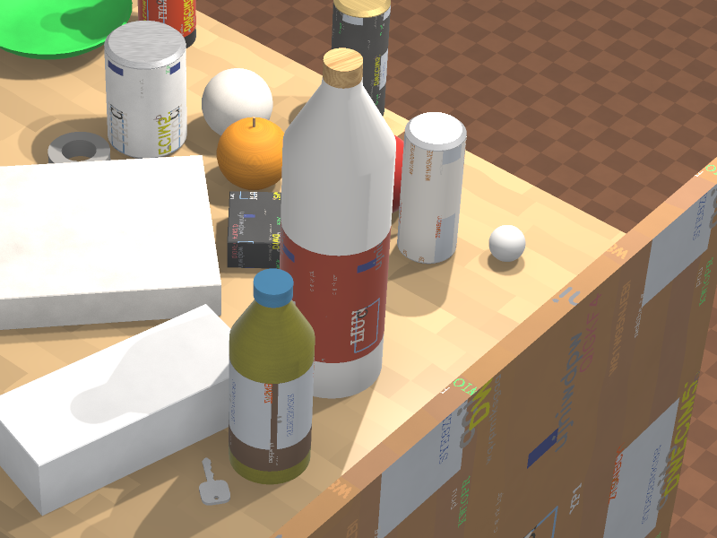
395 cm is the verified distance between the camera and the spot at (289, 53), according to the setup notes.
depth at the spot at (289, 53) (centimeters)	395
